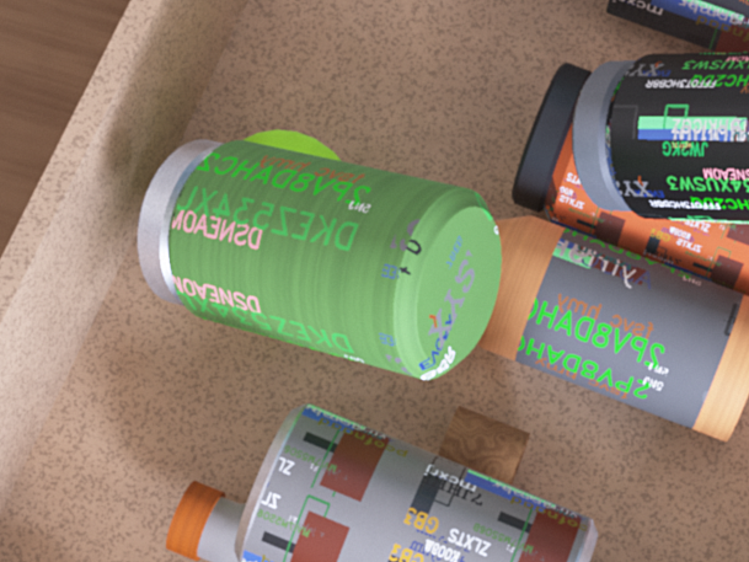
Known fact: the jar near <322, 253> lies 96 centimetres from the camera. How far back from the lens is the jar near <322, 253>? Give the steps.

Distance from the camera = 96.0 cm (from the question)
There's nothing to calculate: the depth is 96.0 cm.
